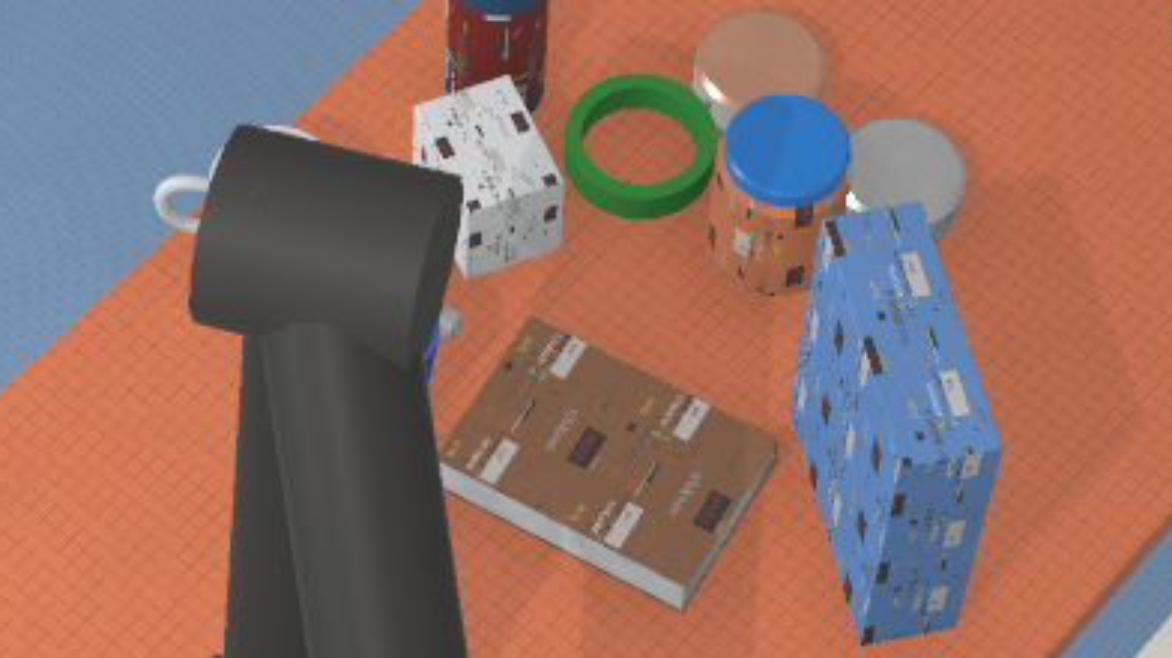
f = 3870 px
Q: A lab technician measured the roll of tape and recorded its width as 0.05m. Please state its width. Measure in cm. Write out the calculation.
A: Actual size = 5.0 cm (given)
So the width is 5.0 cm.
